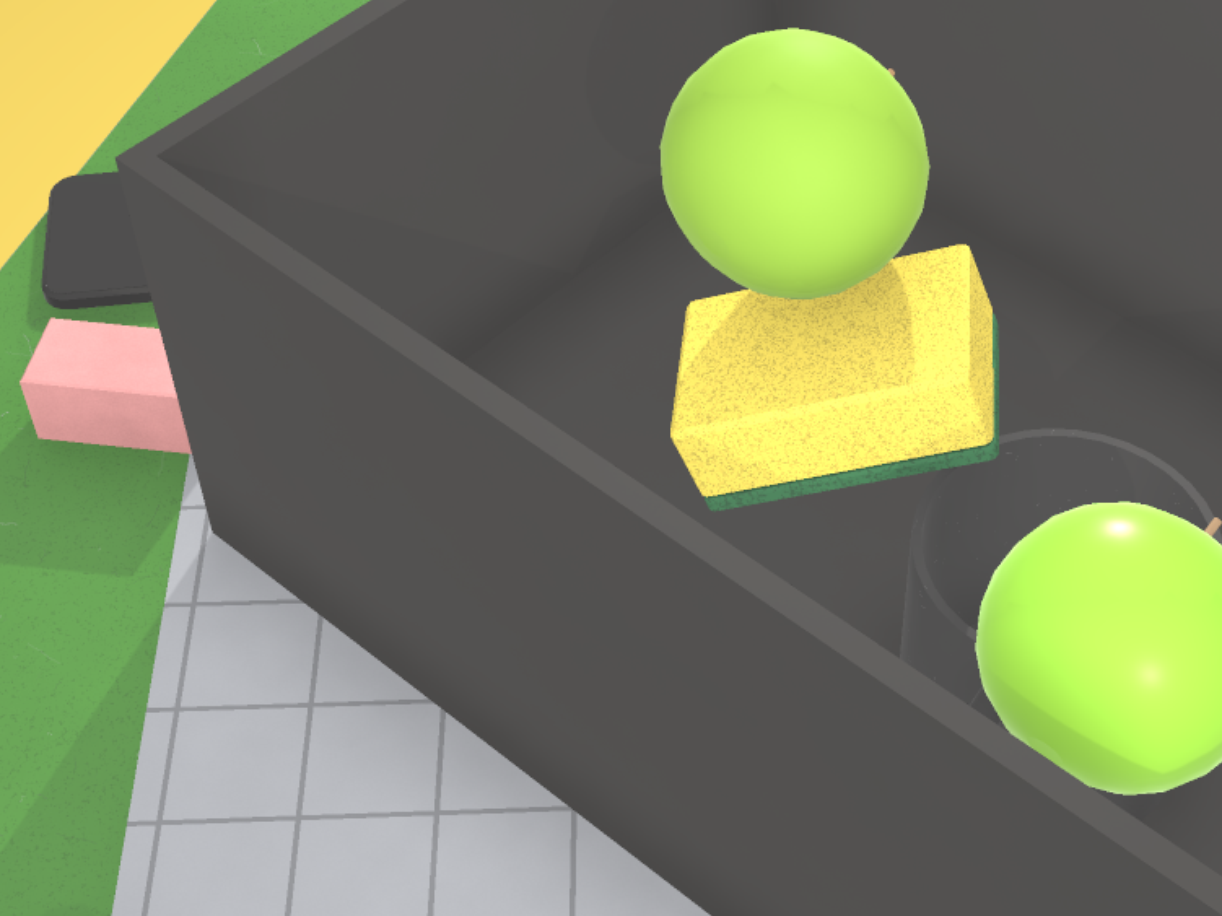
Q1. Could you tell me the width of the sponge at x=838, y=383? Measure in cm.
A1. 5.9 cm

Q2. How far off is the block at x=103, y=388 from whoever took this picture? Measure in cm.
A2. 78.8 cm

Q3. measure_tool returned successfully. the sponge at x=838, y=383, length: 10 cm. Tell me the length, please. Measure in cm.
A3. 10 cm

